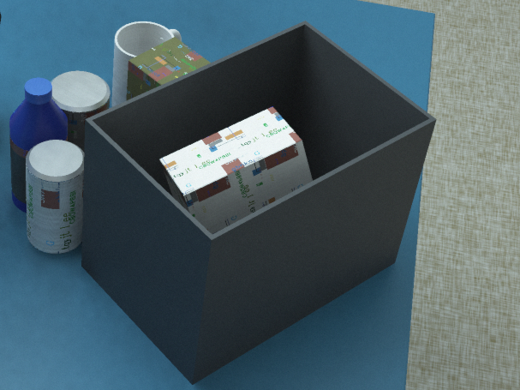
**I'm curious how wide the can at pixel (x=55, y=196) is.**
0.06 metres

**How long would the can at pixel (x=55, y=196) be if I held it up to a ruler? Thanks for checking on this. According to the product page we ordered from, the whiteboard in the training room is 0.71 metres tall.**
0.13 metres

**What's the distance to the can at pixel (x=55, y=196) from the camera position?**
1.32 metres

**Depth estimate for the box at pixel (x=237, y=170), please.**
1.21 metres

